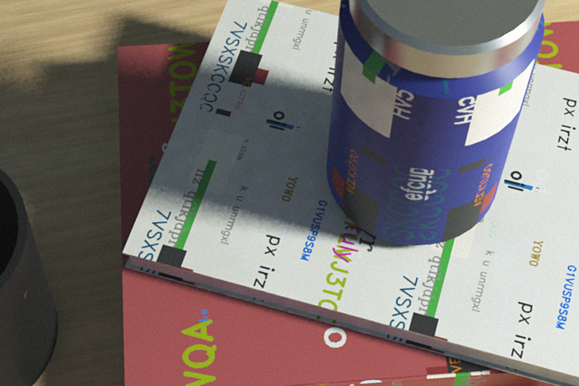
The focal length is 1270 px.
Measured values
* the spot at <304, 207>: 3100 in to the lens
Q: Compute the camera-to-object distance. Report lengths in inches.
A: About 18.9 in, going by the photo. Is 3100 in a typo?
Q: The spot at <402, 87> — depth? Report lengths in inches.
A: approx. 15.3 in
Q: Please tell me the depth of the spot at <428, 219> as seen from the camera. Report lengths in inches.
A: approx. 17.7 in
